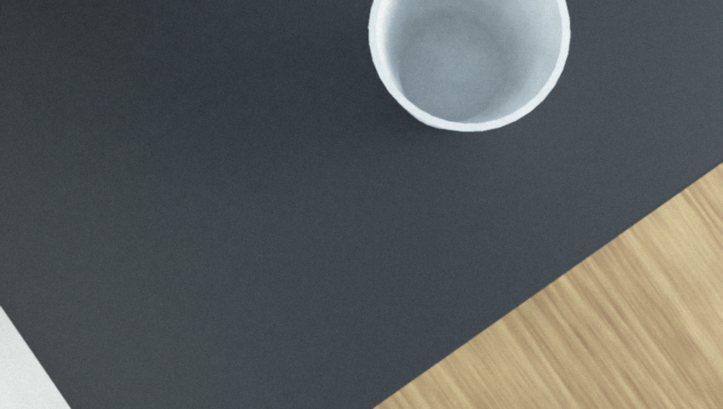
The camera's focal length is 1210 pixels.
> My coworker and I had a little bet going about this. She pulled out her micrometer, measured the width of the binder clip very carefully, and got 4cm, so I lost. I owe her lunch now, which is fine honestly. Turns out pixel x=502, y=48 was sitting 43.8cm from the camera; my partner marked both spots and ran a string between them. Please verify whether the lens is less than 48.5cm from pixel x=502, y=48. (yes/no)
Yes
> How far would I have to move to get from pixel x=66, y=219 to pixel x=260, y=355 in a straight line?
8.7cm
